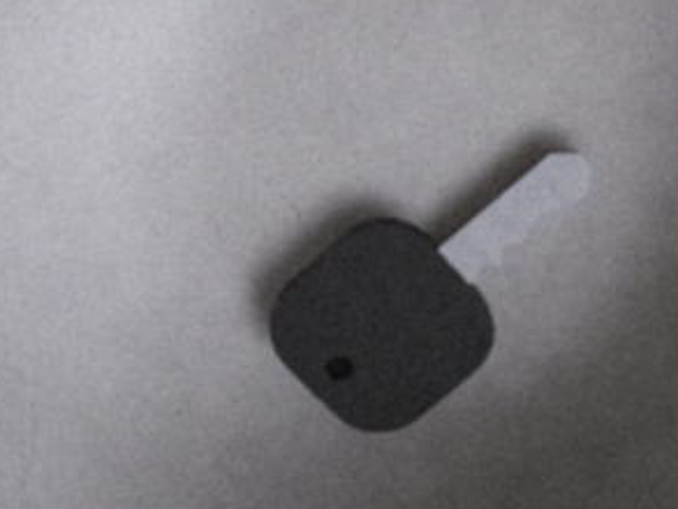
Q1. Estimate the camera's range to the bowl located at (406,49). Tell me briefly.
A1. It's about 5.6 in away.

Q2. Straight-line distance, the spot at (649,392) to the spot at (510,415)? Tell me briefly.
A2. About 0.8 in.

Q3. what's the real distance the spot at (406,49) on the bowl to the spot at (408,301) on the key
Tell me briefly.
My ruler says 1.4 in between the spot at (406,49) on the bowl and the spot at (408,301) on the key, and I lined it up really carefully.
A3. The answer is 1.4 in.

